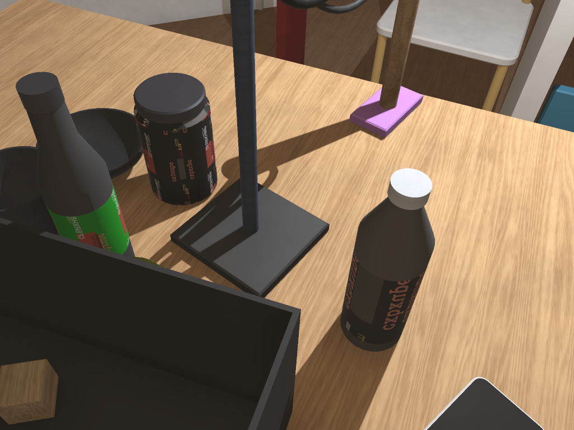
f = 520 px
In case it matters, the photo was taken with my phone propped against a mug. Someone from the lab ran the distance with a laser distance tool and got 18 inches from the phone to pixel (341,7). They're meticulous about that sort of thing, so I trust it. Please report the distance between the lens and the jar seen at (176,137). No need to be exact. ~19 inches
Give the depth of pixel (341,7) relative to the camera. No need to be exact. 18 inches
